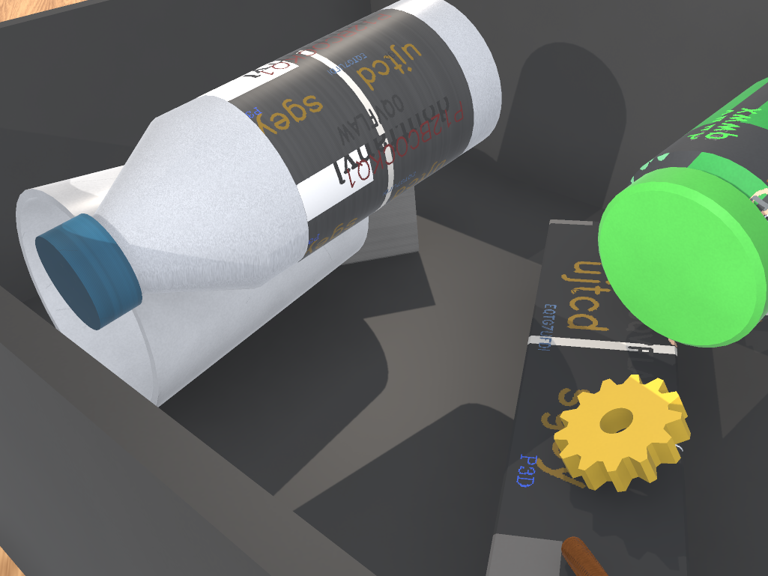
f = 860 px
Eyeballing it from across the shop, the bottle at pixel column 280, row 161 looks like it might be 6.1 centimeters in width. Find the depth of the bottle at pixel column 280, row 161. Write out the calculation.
True span ≈ 5.6 cm
Opposite edges: (229, 82), (312, 252)
Apparent span = √((312 − 229)² + (252 − 82)²) = 189 px
Distance from the camera = focal length × true span ÷ apparent span = 860 × 5.6 ÷ 189 = 25.5 cm
